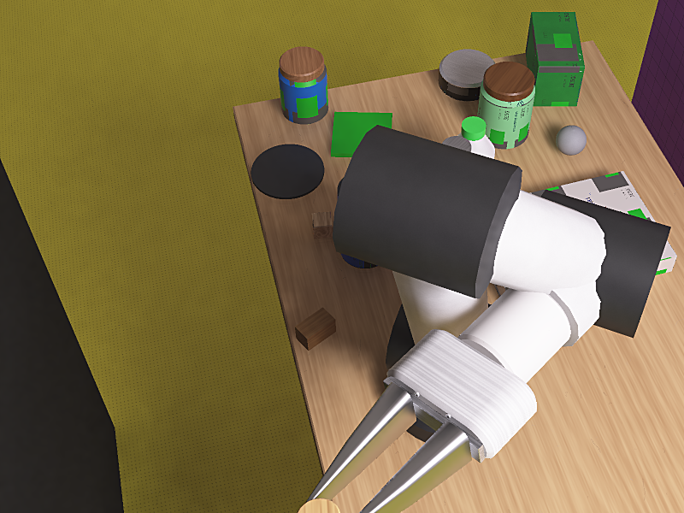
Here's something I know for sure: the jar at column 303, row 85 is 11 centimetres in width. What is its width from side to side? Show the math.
True size = 11.0 cm (as stated)
So the width is 11.0 cm.
